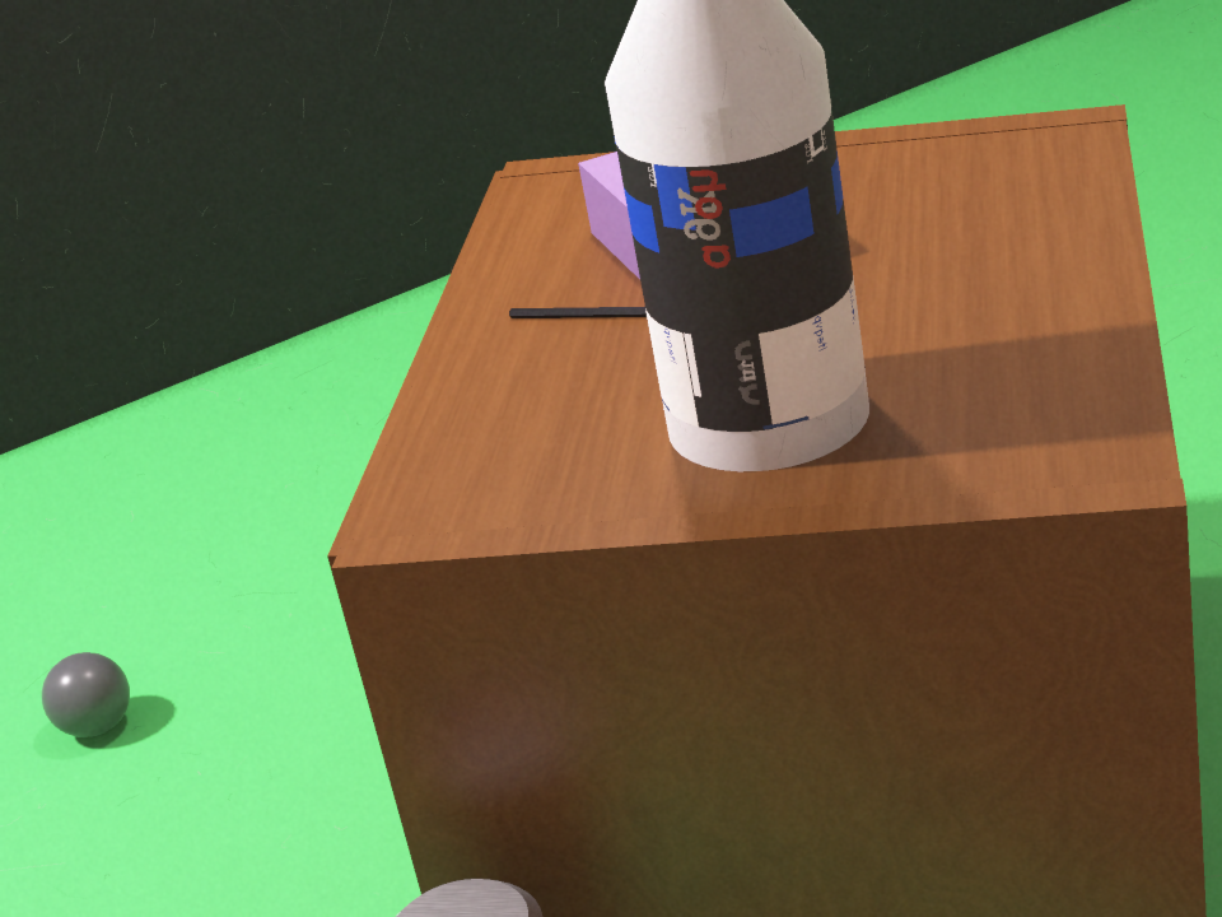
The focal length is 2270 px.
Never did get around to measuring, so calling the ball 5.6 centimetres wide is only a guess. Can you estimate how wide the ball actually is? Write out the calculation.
Depth ≈ 105.6 cm
Endpoints: (41, 694), (129, 694)
Span in the image = 129 − 41 = 88 px
Real span = depth × span in the image ÷ focal length = 105.6 × 88 ÷ 2270 = 4.1 cm
